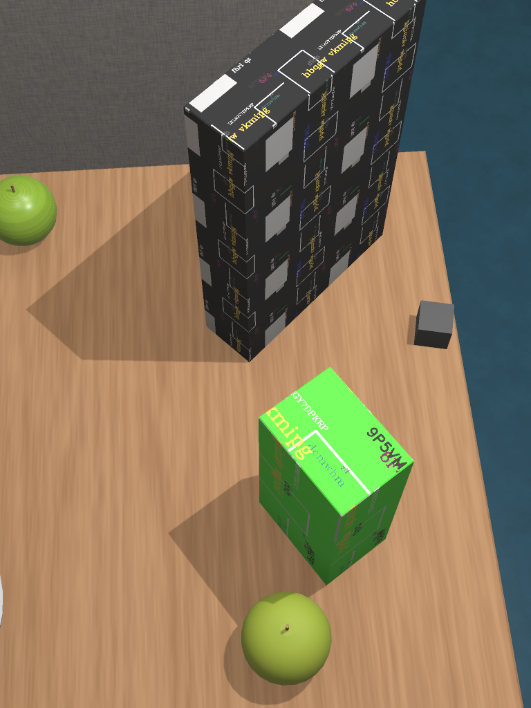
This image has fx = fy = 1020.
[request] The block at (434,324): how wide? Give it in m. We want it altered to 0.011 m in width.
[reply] 0.032 m.
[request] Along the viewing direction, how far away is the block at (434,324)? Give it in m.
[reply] 0.896 m.
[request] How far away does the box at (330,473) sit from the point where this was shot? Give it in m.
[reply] 0.673 m.
